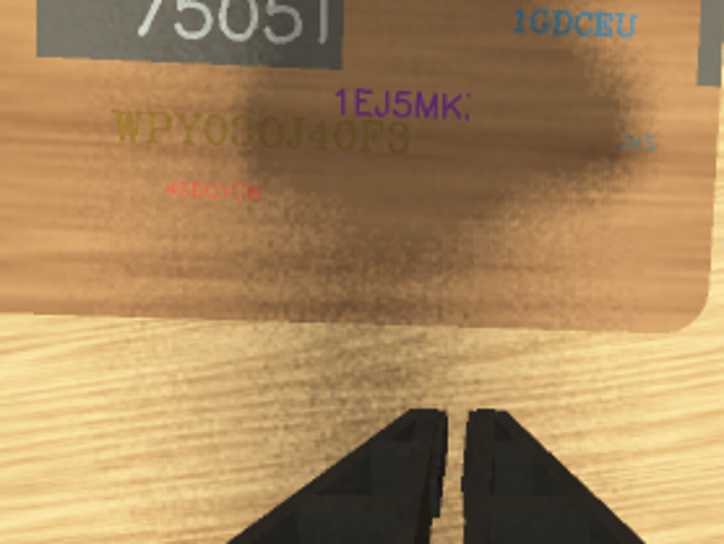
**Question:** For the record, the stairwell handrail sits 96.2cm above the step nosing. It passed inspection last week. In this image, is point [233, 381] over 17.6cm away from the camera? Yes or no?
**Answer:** yes

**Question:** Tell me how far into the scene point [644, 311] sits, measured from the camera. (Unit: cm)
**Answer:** 18.9

